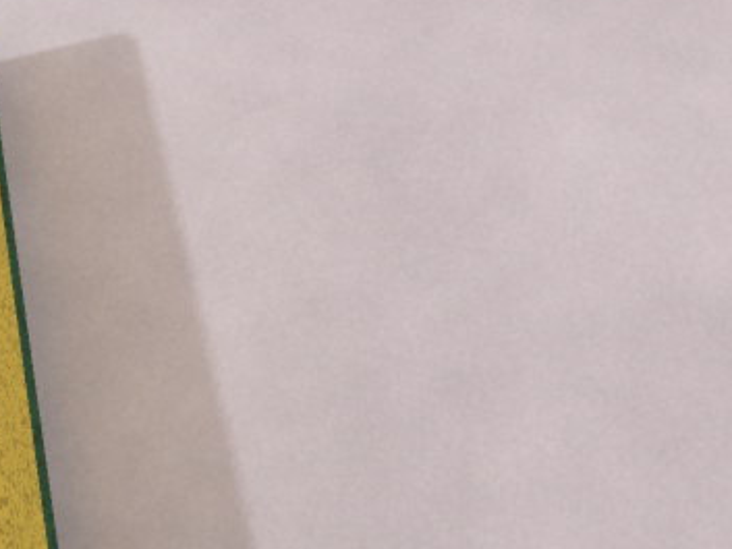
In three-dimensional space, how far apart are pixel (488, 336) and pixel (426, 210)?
0.026 meters
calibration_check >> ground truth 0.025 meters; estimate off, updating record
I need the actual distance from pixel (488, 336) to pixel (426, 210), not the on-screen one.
0.025 meters
